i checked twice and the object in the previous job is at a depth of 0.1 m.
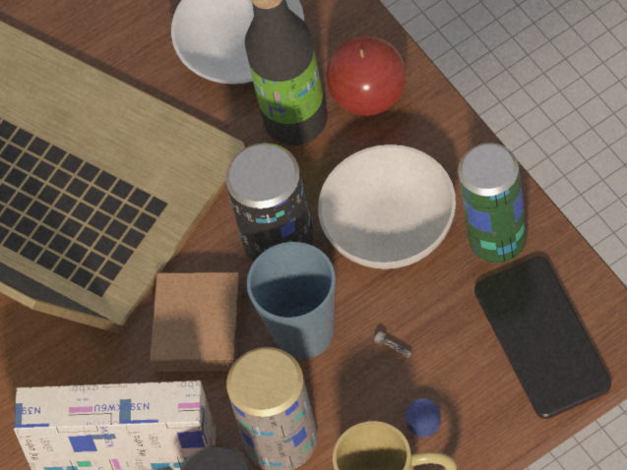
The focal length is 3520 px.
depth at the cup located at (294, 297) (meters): 3.2
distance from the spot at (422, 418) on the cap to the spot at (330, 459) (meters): 0.1
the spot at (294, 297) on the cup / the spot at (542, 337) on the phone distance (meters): 0.2
